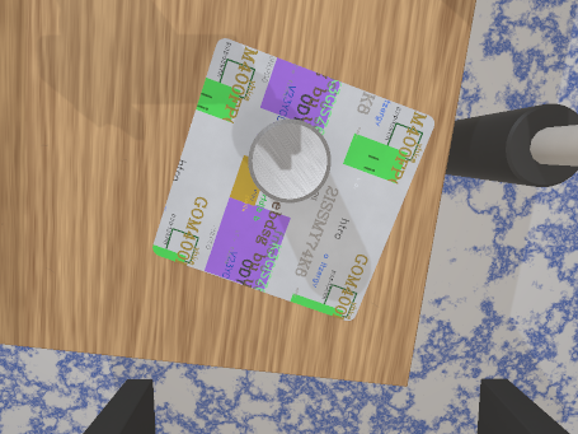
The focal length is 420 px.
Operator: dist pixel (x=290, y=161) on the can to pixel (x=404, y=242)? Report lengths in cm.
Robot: 20.2
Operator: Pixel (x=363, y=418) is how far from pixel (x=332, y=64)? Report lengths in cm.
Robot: 117.7
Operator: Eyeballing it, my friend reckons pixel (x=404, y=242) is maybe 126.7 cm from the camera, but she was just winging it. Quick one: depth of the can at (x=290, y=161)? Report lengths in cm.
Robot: 37
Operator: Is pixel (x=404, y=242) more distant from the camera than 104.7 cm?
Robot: No.
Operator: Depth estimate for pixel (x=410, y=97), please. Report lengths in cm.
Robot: 47.3
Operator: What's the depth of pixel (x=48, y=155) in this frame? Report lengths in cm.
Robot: 47.4
